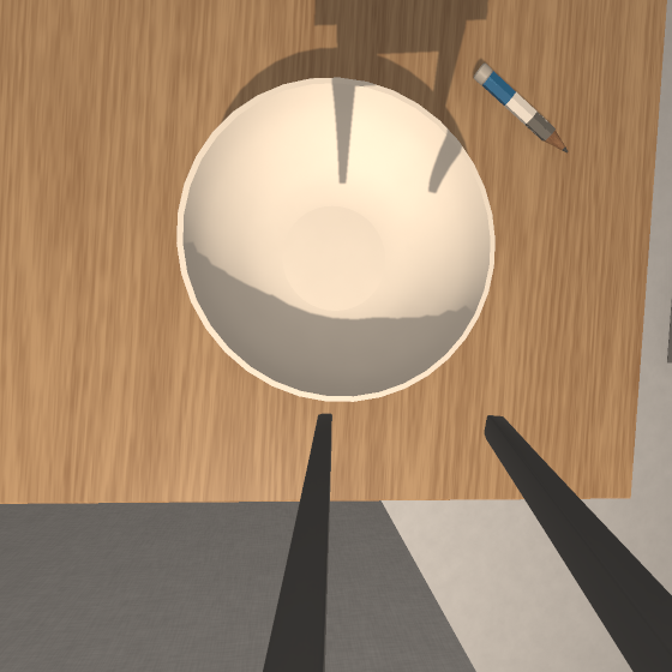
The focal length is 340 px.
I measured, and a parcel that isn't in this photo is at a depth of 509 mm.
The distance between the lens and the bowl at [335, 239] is 230 mm.
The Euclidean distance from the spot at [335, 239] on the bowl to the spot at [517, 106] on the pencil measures 163 mm.
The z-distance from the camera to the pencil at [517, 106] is 243 mm.
